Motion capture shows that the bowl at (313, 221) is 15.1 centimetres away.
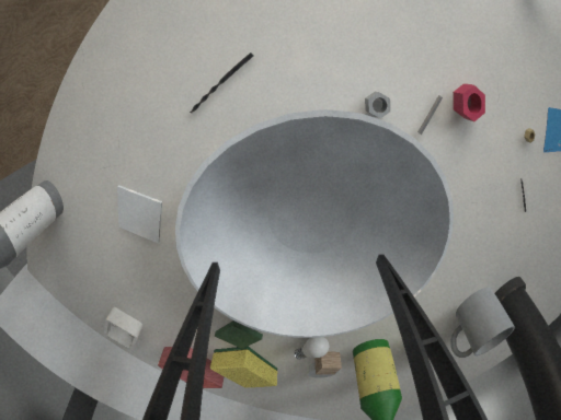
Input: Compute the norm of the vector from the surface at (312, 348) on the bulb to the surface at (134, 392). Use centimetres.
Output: ~35.8 centimetres
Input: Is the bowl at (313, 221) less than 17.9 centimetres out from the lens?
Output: yes
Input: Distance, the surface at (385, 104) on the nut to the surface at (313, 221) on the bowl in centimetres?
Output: ~8.4 centimetres
